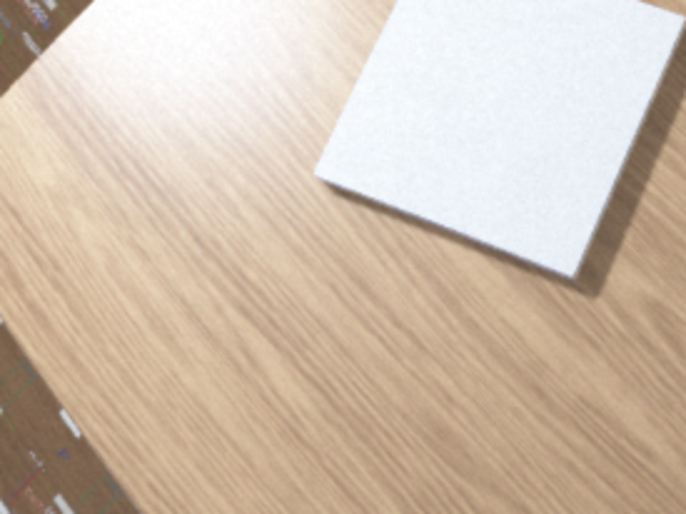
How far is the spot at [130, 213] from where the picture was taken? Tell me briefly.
I'd estimate 40.9 cm.
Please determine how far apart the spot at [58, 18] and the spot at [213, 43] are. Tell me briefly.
They're about 117.5 cm apart.
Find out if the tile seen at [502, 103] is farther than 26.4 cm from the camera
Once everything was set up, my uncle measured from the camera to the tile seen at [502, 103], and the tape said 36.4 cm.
yes
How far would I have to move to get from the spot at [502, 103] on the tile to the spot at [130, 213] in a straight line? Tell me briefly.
14.5 cm
